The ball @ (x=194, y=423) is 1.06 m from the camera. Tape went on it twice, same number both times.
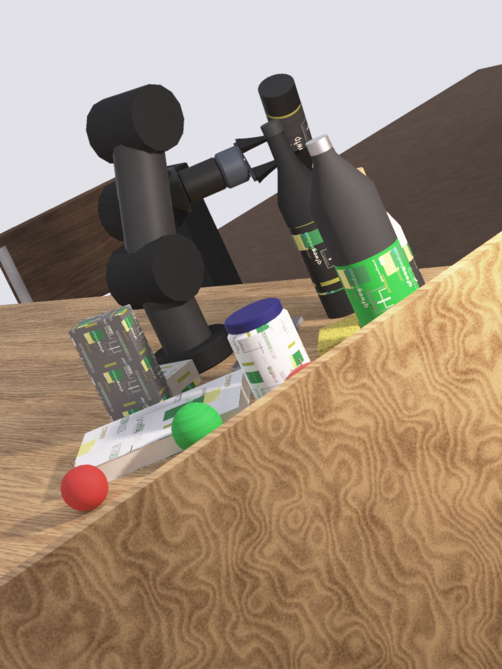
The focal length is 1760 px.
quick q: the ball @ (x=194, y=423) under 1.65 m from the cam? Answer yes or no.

yes

